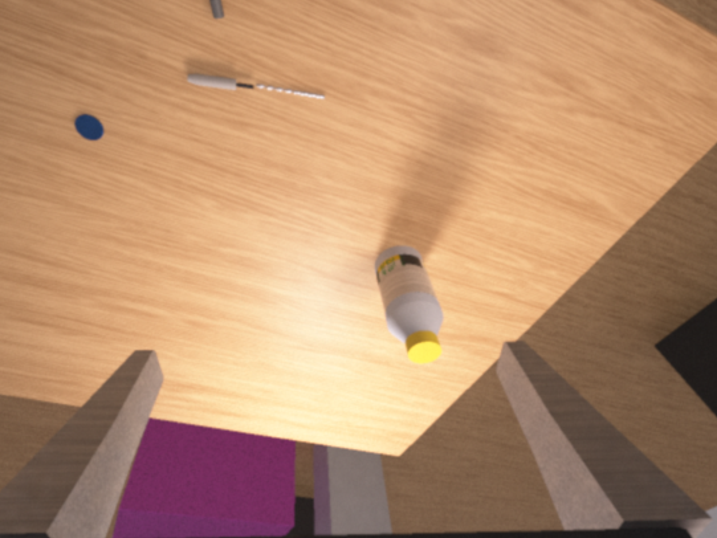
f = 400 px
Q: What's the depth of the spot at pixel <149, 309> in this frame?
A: 45.9 centimeters
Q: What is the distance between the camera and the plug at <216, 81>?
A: 29.6 centimeters
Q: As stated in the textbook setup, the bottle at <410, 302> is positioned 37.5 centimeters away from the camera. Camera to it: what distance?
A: 37.5 centimeters
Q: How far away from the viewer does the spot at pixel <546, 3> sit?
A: 30 centimeters
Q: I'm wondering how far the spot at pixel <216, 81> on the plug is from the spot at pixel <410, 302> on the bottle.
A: 25.3 centimeters
